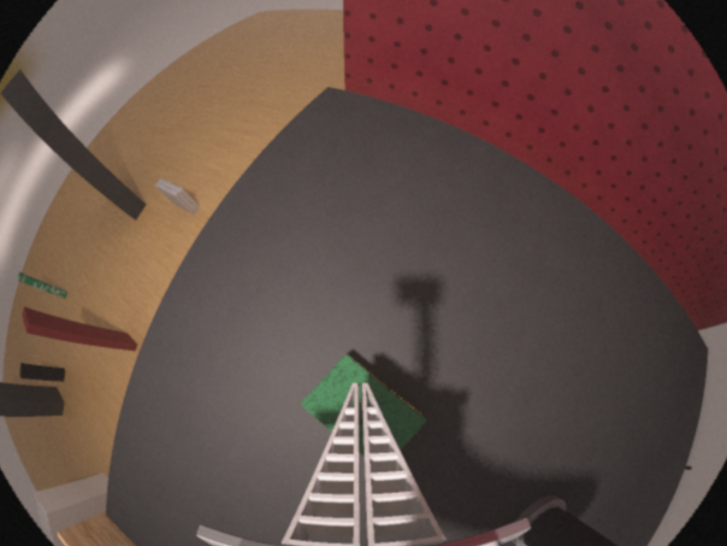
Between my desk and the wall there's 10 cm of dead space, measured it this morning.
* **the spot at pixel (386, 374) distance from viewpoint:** 24 cm
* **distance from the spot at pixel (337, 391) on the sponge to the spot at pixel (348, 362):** 3 cm
